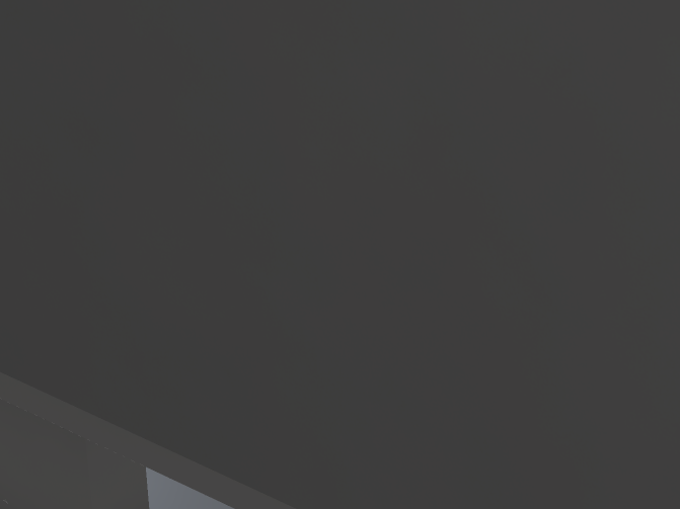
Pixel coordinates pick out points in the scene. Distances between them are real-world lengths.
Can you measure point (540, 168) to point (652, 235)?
The distance is about 1.4 inches.
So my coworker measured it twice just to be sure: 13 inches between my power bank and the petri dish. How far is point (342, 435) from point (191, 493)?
About 8.1 inches apart.
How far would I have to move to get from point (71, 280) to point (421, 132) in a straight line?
Roughly 6.6 inches.
